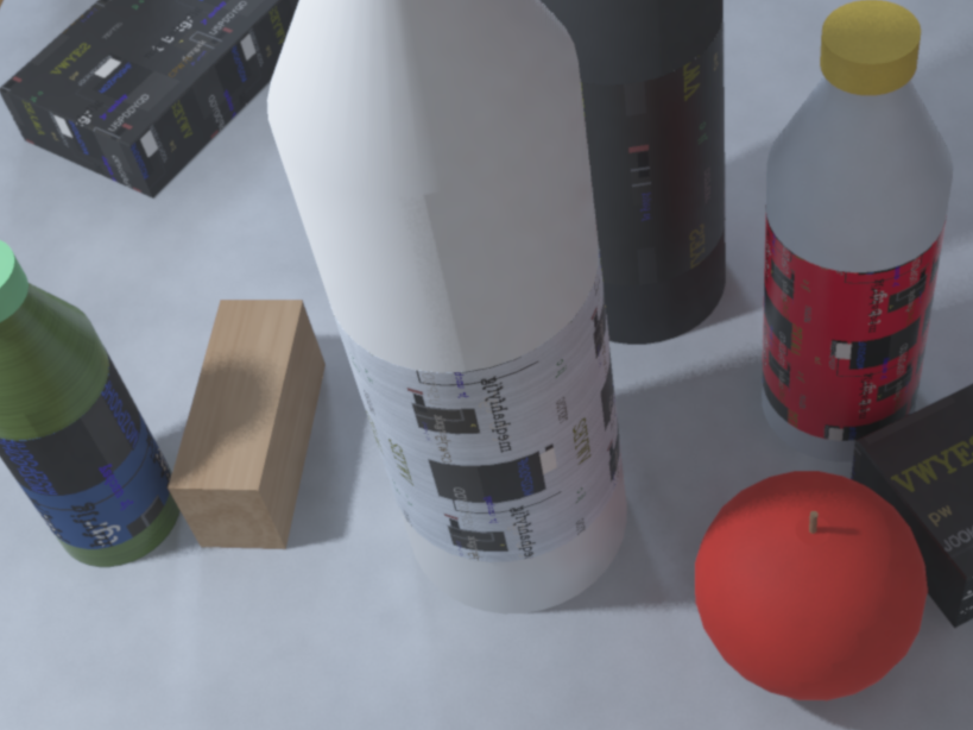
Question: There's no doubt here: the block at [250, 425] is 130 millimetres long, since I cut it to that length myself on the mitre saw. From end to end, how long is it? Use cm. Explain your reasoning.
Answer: Real size = 13.0 cm (from the question)
No estimate is needed, so the answer is 13.0 cm.
